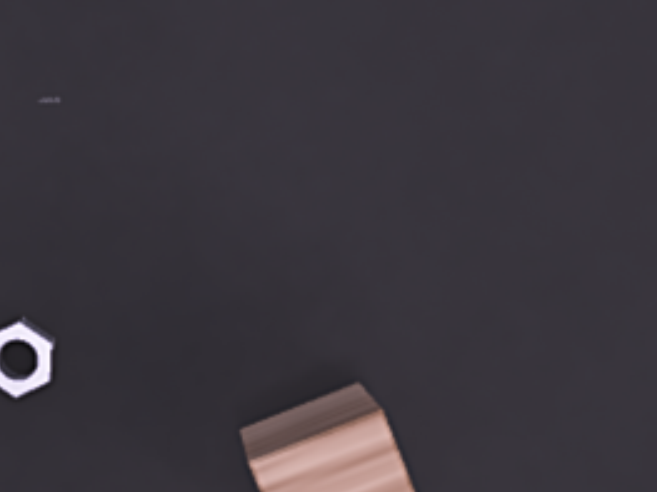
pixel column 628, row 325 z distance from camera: 27.3 cm.
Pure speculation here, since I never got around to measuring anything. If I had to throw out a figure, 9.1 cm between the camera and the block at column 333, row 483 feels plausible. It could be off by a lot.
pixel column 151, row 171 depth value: 25.4 cm.
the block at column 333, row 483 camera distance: 23.3 cm.
